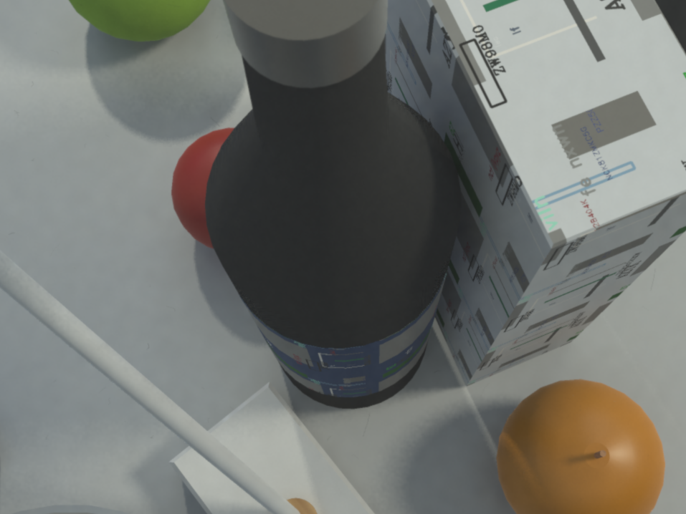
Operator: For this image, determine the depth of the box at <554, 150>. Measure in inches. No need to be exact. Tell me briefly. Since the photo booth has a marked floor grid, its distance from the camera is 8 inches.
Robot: That's 8 inches.
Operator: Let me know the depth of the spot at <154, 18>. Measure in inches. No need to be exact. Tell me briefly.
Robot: The camera is 16 inches from the spot at <154, 18>.
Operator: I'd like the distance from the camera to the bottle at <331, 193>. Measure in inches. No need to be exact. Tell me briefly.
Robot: The camera is 8 inches from the bottle at <331, 193>.
